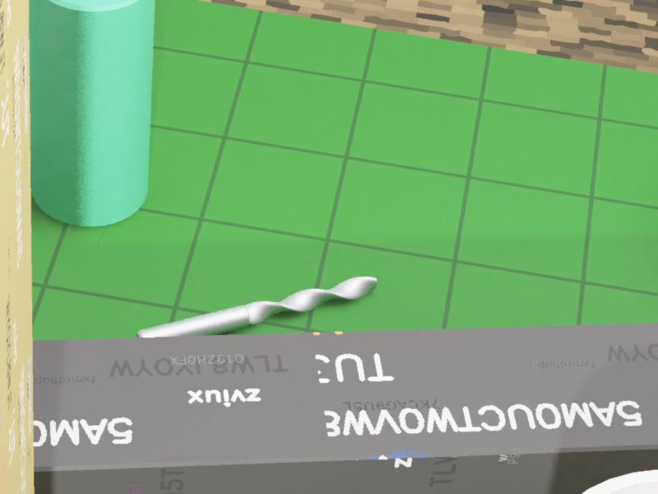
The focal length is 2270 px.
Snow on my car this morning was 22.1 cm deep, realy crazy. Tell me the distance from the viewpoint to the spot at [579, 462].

56 cm, roughly.

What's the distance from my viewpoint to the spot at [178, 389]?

I'd estimate 56 cm.

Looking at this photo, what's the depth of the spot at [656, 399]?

About 57.1 cm from the camera.

